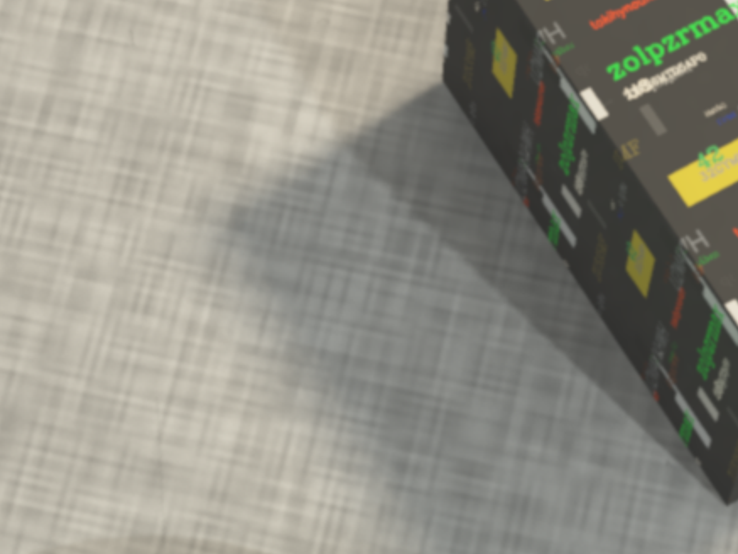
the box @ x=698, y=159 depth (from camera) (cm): 88.1
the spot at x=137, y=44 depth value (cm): 100
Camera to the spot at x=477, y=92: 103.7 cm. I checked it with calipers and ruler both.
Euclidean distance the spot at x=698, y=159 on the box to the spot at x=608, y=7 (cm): 5.4
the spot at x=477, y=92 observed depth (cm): 103.7
